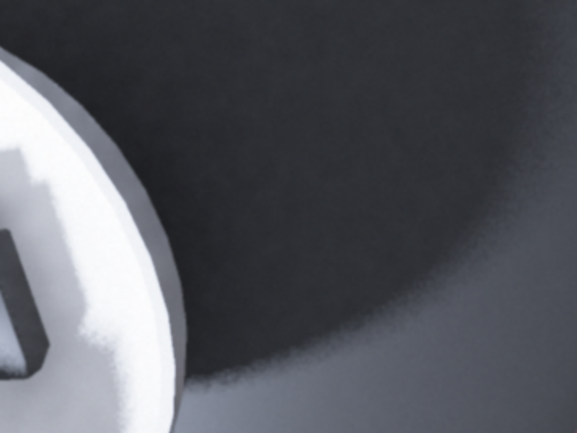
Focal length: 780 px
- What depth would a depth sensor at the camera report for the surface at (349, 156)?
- 16.6 cm.
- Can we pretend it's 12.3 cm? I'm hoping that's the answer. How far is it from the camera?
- 16.6 cm.
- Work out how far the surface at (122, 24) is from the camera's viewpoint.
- 17.4 cm.
